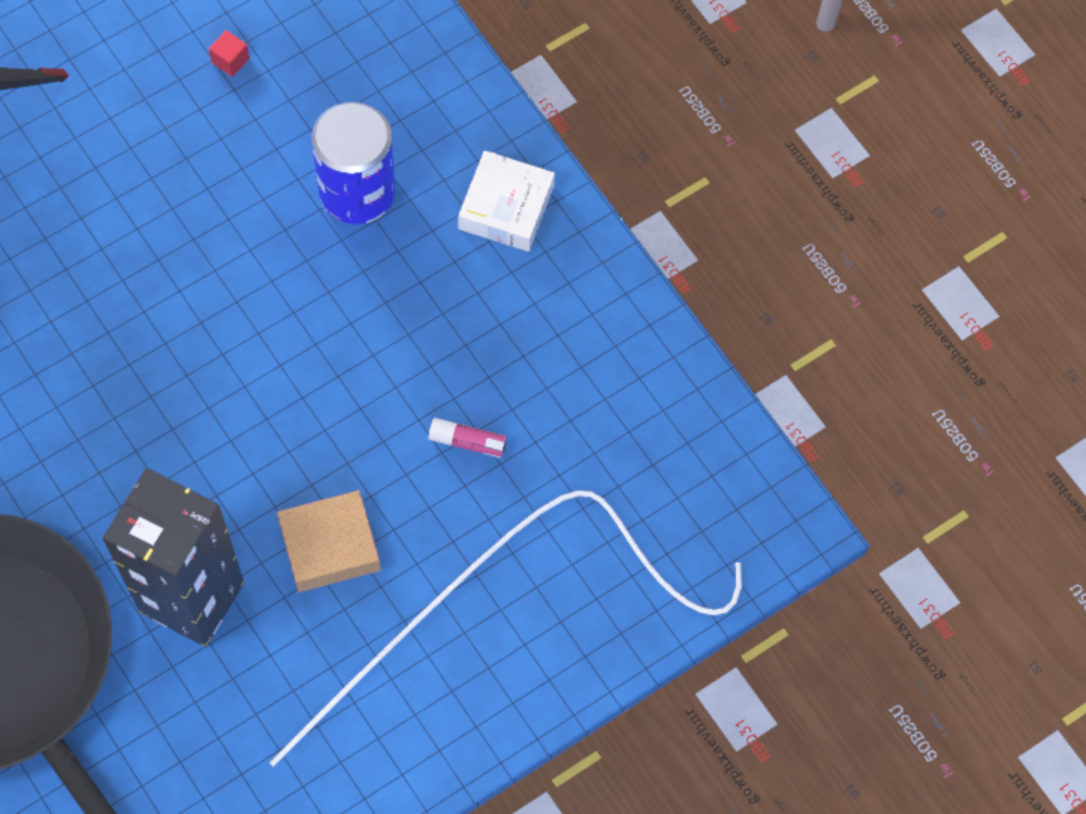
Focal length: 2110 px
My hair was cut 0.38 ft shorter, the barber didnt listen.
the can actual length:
0.4 ft
